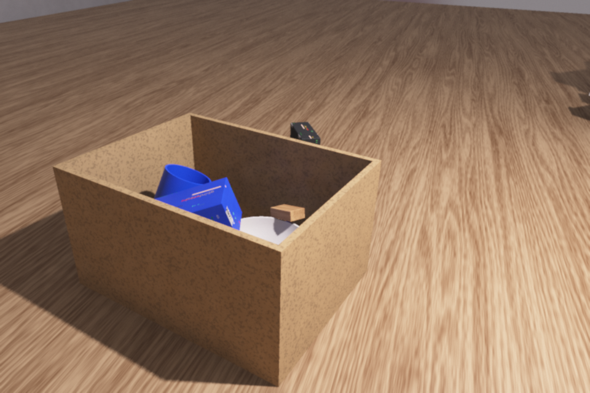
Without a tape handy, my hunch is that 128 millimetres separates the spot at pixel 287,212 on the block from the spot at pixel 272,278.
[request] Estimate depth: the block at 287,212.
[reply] 769 millimetres
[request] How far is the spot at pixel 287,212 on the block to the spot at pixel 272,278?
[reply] 225 millimetres
